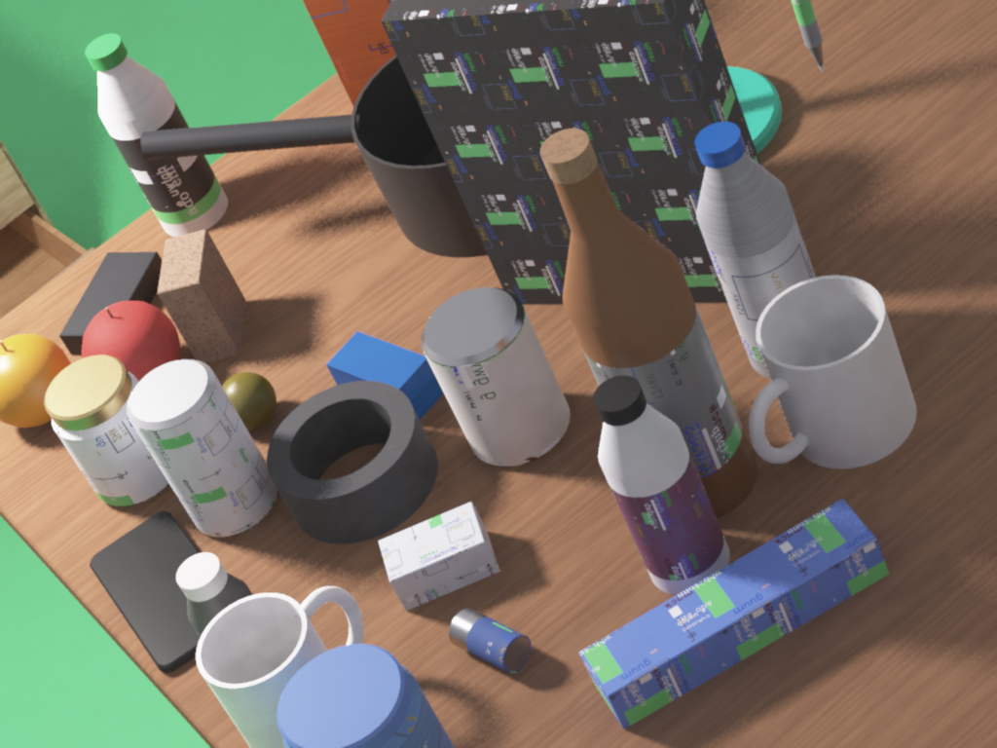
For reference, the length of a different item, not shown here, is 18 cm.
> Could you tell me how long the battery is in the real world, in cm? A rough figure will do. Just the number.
6
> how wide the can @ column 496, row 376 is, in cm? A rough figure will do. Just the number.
7
